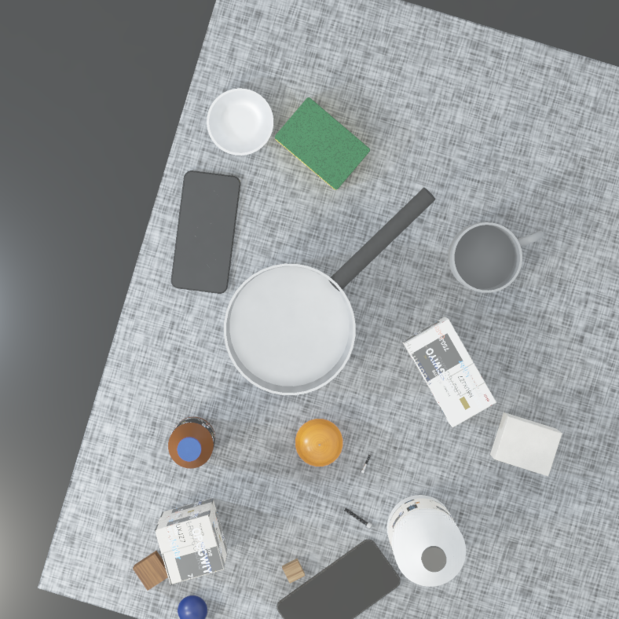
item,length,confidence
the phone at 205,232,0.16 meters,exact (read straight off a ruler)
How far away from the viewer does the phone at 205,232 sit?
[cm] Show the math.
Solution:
Real span = 16.0 cm (as stated)
Edge pixels: (198, 291), (213, 173)
Span in pixels = √((213 − 198)² + (291 − 173)²) = 119 px
Focal length ≈ 2480 px
Depth = focal length × real span / span in pixels = 2480 × 16.0 / 119 = 333.4 cm
